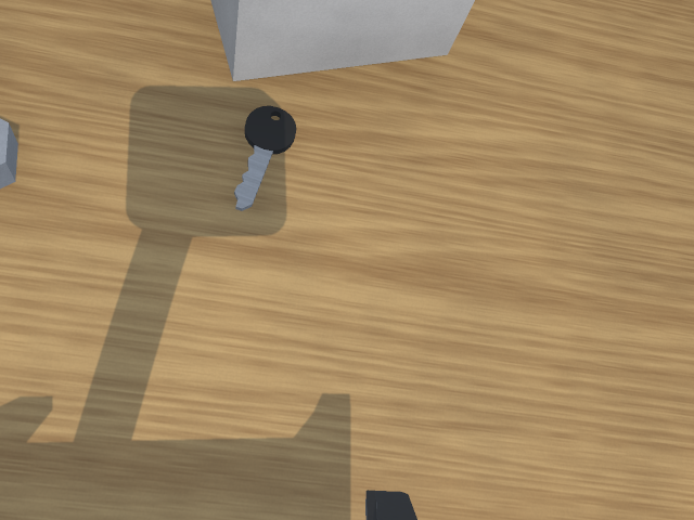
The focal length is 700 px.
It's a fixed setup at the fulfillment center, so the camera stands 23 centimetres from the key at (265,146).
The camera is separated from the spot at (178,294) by 21 centimetres.
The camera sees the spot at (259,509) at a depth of 19 centimetres.
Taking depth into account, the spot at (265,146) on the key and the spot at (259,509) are 11 centimetres apart.
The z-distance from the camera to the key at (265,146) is 23 centimetres.
